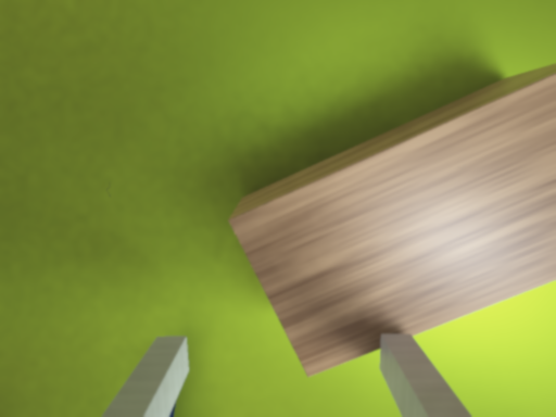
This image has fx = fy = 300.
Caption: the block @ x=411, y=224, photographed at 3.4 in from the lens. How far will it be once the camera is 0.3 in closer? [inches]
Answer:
3.1 in
